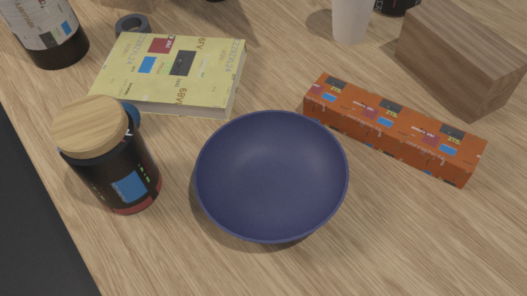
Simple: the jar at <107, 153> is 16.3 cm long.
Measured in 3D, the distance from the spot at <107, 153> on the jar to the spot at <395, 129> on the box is 36.3 cm.
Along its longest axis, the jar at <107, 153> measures 16.3 cm.
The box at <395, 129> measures 7.1 cm across.
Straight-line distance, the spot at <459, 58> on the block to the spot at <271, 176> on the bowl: 30.5 cm.
